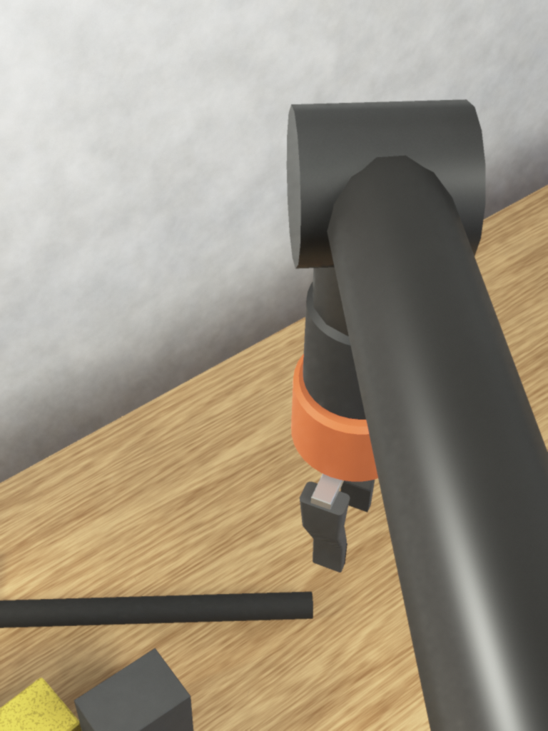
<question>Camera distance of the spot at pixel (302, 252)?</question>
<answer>Approximately 0.474 metres.</answer>
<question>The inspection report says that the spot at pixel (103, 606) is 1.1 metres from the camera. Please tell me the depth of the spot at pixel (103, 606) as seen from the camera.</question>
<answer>That's 1.1 metres.</answer>
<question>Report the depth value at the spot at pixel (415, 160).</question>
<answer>Depth: 0.482 metres.</answer>
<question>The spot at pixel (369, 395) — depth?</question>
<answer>Depth: 0.397 metres.</answer>
